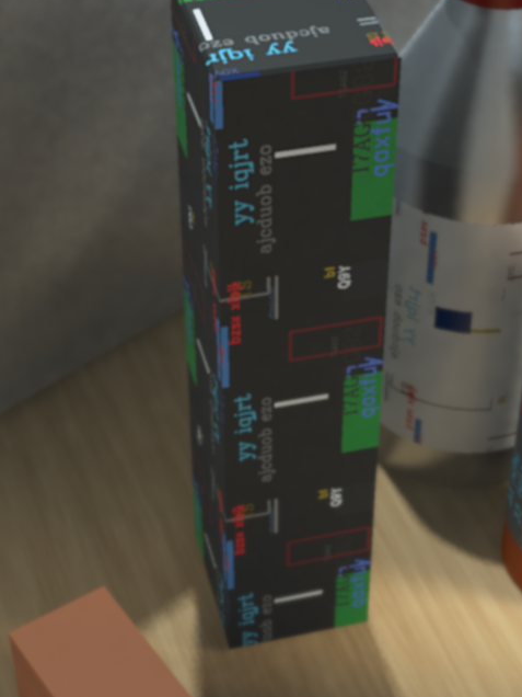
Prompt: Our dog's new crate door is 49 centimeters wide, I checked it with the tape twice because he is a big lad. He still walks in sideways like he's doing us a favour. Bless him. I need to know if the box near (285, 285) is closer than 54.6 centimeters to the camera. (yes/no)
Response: Yes.

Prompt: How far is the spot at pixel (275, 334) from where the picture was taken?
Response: 36.3 centimeters.

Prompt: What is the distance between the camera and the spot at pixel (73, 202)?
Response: 44.5 centimeters.

